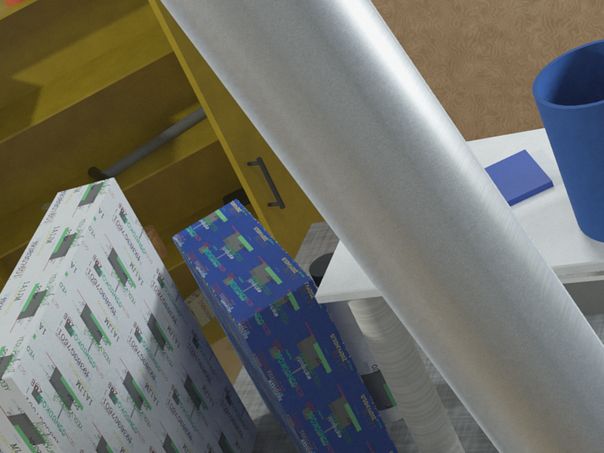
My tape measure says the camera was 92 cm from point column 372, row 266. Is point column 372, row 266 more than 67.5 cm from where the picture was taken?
Yes.
